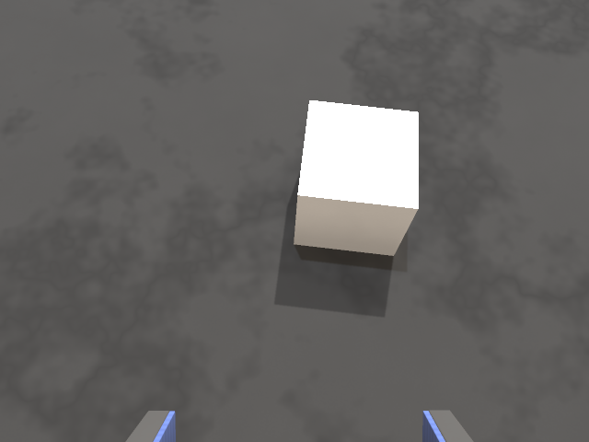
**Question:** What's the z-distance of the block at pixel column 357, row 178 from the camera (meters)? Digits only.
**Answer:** 0.225

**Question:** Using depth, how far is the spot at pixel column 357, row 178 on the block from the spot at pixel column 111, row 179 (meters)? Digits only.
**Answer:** 0.134

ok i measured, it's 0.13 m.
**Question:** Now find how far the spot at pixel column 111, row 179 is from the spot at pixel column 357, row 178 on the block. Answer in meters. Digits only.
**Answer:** 0.13

